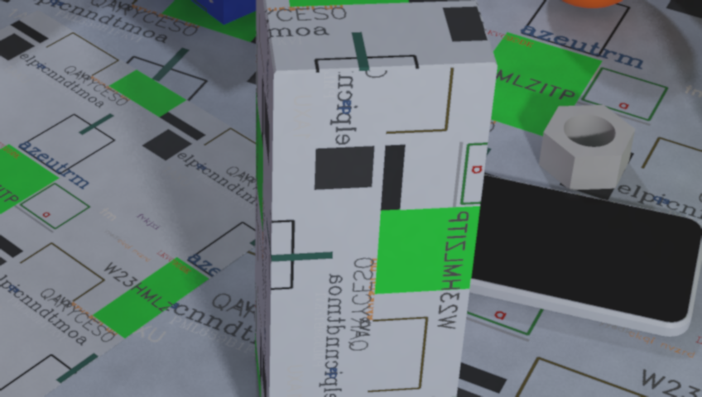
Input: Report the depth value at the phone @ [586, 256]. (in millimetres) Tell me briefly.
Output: 734mm, roughly.
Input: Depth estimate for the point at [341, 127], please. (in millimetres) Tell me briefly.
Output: Roughly 532mm.
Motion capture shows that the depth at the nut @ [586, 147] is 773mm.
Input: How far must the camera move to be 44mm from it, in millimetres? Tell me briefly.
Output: Going by the figure you gave, it's 729mm.
